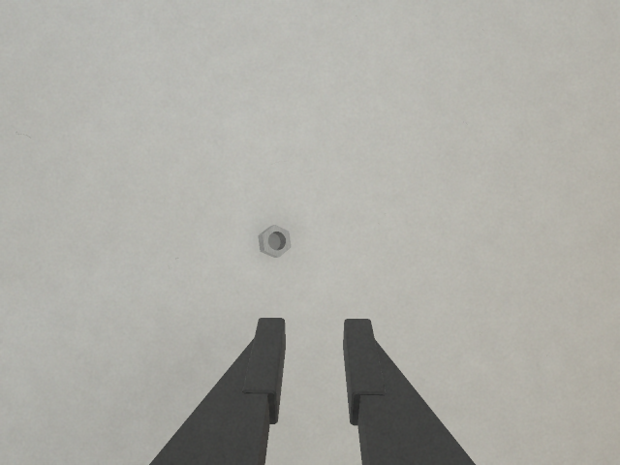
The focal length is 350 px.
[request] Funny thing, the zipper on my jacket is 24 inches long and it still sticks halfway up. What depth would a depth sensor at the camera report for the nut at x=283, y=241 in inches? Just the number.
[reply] 6.4
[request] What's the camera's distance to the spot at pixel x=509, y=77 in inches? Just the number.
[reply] 10.1
